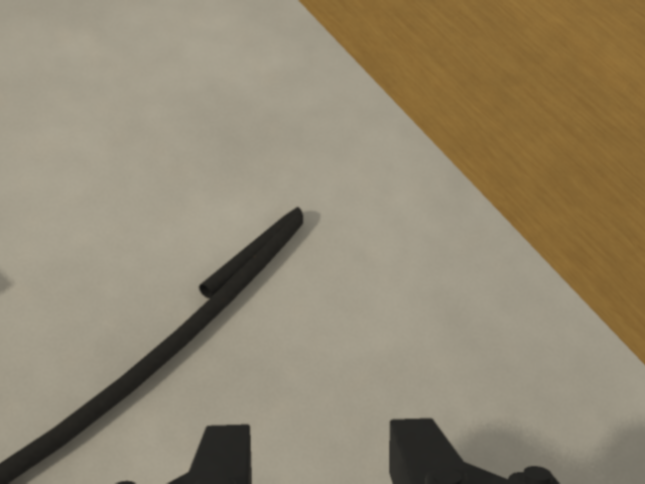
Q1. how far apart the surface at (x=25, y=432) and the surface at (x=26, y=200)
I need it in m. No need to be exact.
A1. Around 0.08 m.

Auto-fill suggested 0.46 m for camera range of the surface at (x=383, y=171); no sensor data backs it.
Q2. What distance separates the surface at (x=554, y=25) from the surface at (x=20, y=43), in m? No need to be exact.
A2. Around 2.06 m.

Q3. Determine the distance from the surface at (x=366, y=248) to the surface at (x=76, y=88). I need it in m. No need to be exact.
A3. Around 0.13 m.

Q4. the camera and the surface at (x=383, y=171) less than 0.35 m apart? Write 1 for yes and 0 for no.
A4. 1

